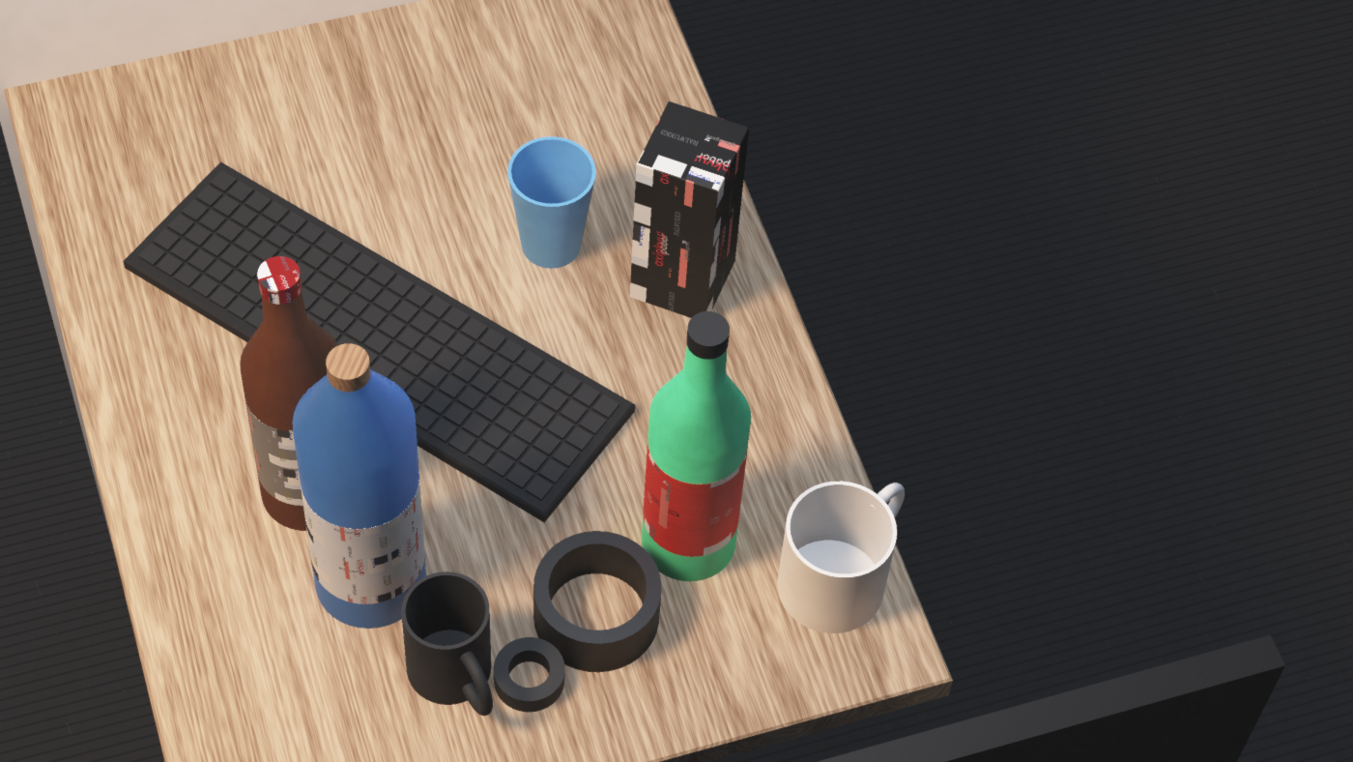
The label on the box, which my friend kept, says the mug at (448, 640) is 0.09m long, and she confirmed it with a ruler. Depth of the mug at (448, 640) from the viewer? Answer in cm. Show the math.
Physical span = 9.0 cm, as given
Endpoints: (444, 571), (448, 704)
Span in pixels = sqrt((448 - 444)^2 + (704 - 571)^2) = 133 px
Focal length ≈ 2700 px
Depth = focal length * physical span / span in pixels = 2700 * 9.0 / 133 = 182.7 cm
